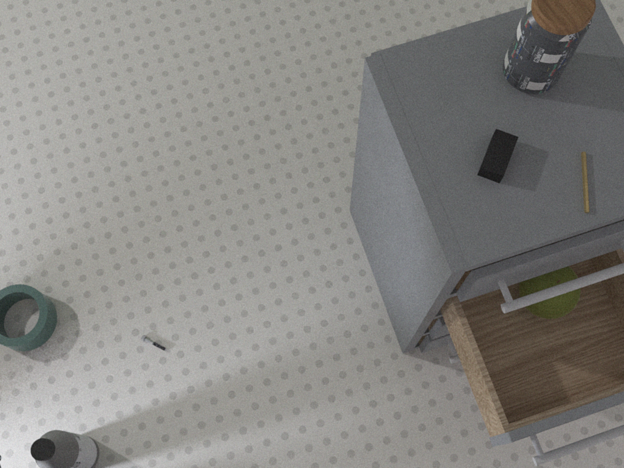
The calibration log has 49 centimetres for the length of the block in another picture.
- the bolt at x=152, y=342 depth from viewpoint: 127.3 centimetres
